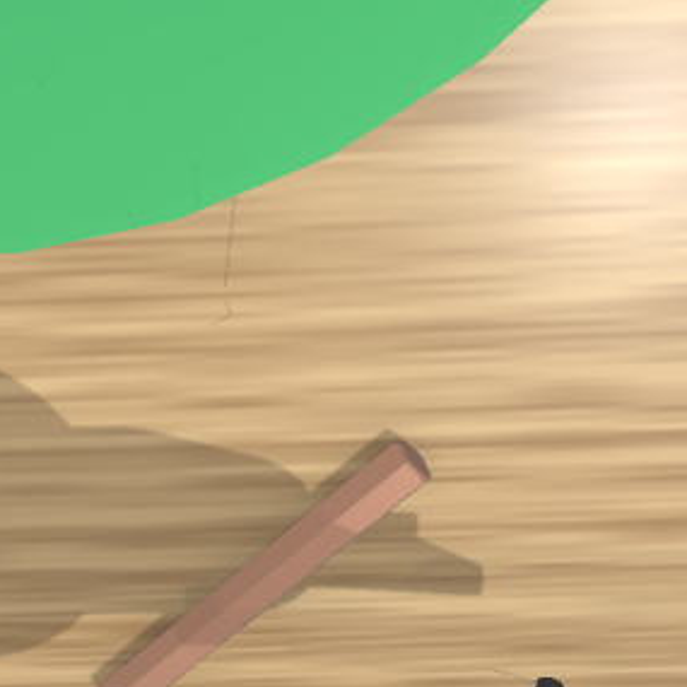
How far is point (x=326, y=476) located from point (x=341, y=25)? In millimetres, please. ~76 millimeters
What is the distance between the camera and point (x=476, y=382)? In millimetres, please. ~156 millimeters
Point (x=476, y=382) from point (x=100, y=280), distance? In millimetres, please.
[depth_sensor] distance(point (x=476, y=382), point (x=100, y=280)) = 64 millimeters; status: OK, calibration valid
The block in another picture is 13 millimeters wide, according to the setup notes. 64 millimeters
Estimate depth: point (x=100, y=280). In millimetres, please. ~150 millimeters
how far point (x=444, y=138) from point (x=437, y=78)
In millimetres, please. ~24 millimeters
